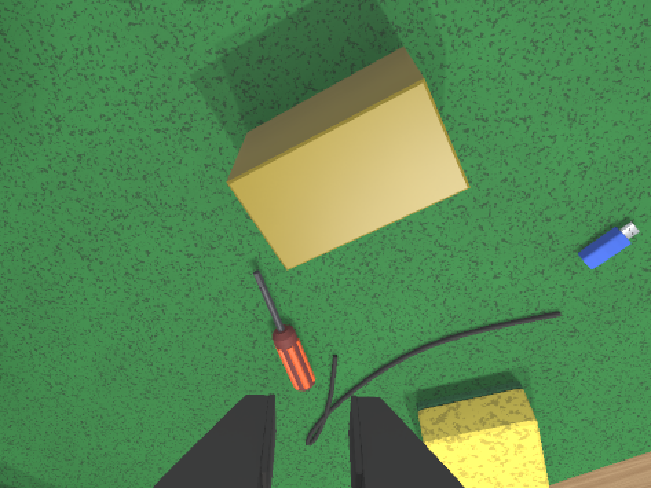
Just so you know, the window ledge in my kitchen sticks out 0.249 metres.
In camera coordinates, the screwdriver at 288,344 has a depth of 0.318 metres.
